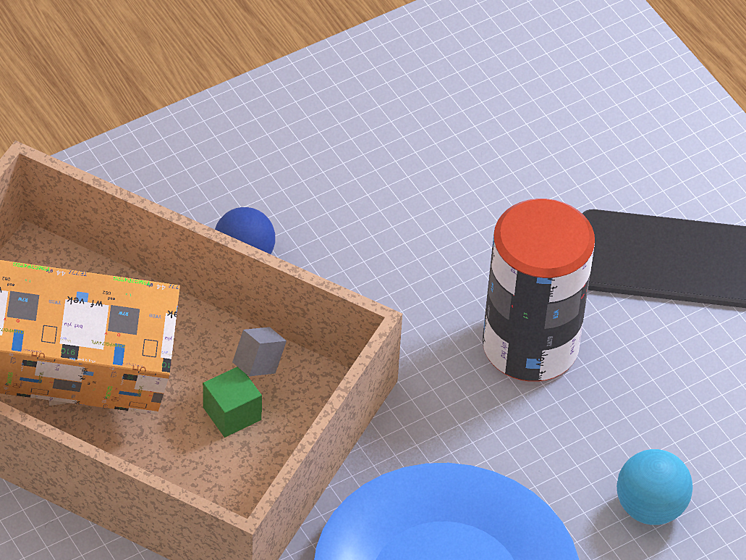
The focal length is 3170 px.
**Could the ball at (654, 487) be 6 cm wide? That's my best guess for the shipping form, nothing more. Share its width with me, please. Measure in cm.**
5 cm

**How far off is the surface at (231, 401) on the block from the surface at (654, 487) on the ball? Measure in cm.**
28 cm

